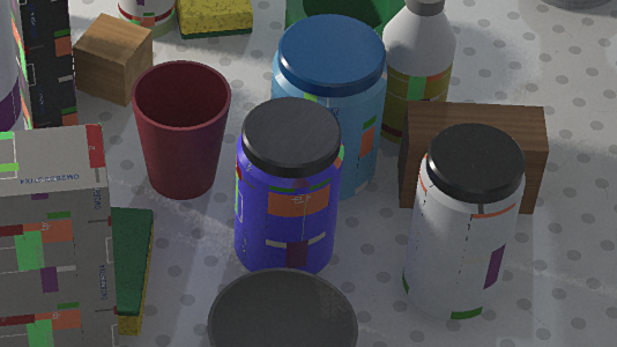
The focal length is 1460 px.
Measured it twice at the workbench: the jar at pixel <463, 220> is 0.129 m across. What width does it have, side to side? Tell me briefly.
The span of the jar at pixel <463, 220> from edge to edge is 0.129 m.
